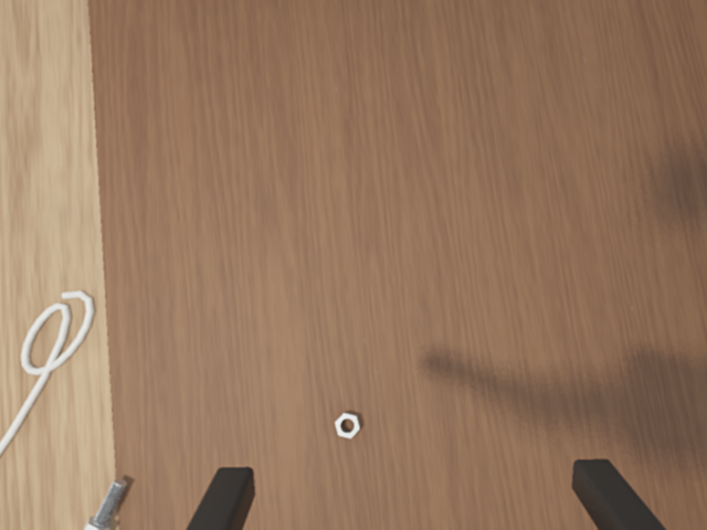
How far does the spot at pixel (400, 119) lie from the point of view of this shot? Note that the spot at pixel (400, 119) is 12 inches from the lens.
12 inches
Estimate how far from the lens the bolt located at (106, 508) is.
10.8 inches
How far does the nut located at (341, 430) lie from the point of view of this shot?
10.9 inches
